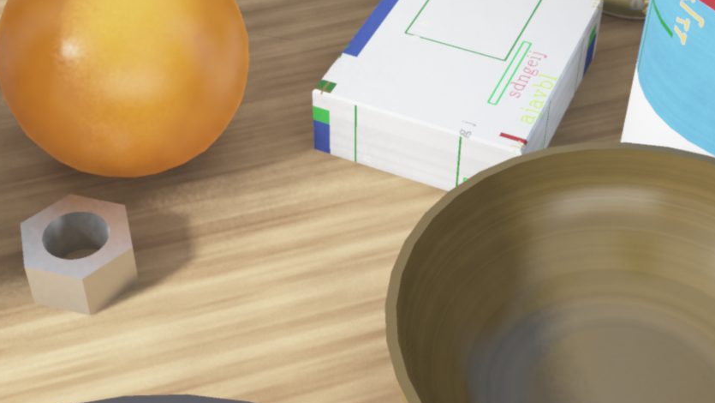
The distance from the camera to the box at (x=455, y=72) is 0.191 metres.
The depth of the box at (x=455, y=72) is 0.191 metres.
